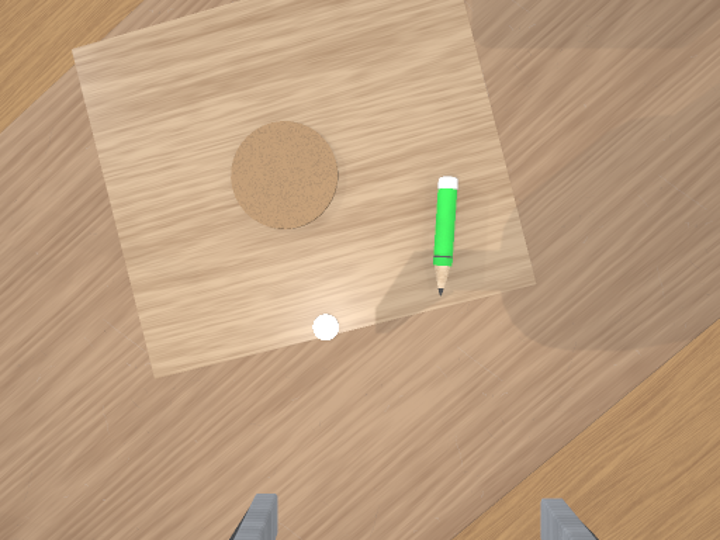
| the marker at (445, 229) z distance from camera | 0.344m |
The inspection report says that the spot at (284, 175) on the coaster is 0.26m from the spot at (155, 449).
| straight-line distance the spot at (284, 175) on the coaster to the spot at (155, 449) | 0.26m |
